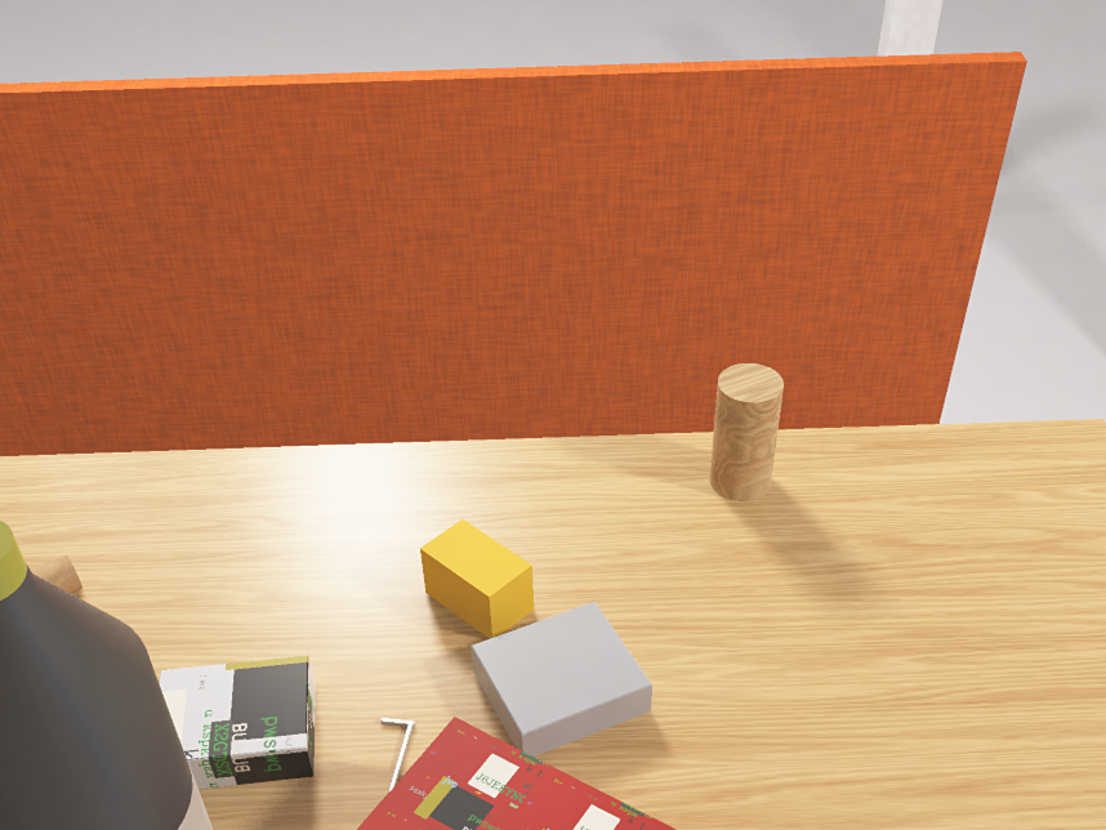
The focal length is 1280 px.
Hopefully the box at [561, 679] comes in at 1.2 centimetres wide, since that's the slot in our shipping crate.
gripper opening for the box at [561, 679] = 9 centimetres
